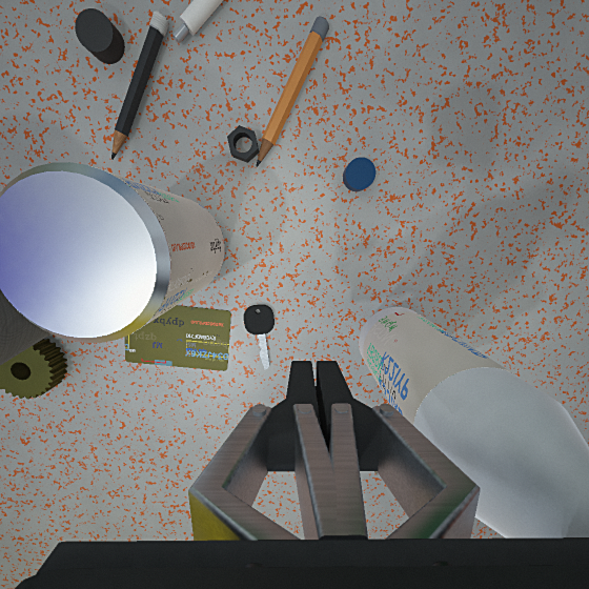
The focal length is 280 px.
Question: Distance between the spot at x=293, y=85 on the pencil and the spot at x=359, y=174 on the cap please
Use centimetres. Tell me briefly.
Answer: approx 7.2 cm

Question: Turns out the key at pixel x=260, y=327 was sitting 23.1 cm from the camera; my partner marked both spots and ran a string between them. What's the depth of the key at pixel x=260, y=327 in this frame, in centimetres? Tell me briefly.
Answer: Depth: 23.1 cm.

